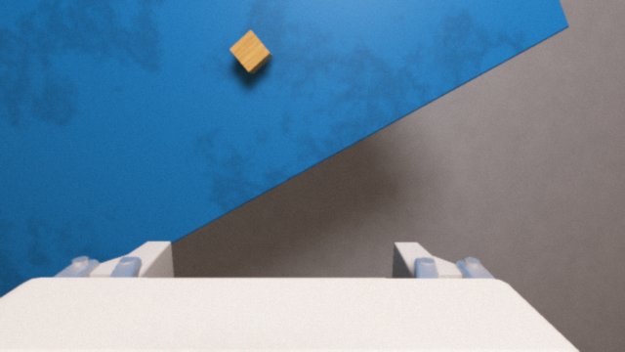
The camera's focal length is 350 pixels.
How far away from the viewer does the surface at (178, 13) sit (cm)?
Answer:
40.7 centimetres
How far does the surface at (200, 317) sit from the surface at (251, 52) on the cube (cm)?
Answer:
36.1 centimetres
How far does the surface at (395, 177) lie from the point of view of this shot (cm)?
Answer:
121 centimetres
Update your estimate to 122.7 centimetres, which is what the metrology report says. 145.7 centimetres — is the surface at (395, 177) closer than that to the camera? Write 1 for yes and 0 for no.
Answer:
1
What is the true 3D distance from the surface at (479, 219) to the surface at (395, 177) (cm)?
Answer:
34.7 centimetres
